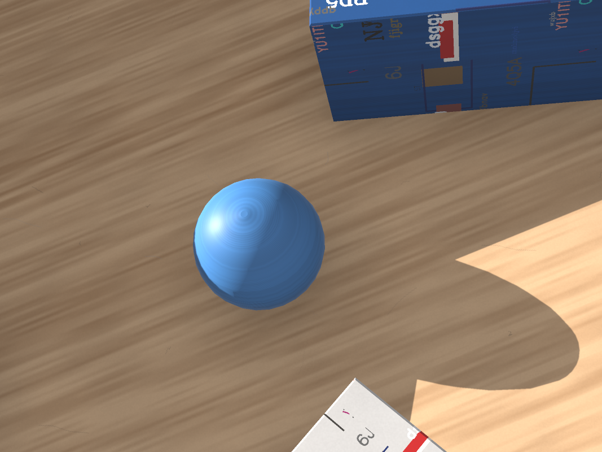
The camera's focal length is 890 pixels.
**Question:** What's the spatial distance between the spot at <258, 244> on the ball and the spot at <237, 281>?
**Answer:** 0.019m.

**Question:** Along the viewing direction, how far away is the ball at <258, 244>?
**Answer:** 0.356m.

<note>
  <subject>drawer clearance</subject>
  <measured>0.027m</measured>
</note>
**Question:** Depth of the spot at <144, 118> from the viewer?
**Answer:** 0.462m.

